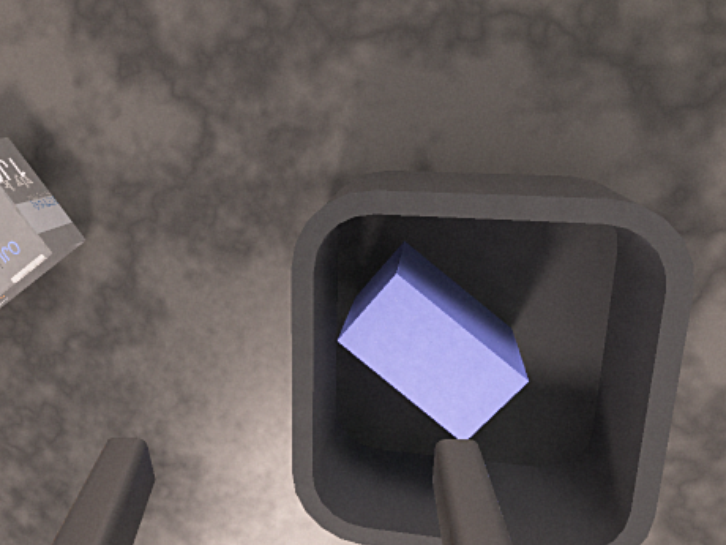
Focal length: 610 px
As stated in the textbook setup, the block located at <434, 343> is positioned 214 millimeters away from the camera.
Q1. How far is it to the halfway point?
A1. 107 millimeters

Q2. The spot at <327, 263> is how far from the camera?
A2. Around 235 millimeters

